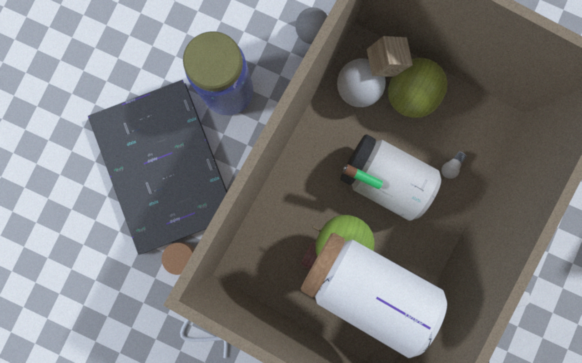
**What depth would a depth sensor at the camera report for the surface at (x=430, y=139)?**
55.3 cm.

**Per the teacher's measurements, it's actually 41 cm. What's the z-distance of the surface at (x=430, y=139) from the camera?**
41 cm.

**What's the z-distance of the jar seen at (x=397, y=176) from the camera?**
35.8 cm.

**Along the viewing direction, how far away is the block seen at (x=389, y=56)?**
35 cm.

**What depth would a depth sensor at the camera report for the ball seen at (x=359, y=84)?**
37.3 cm.

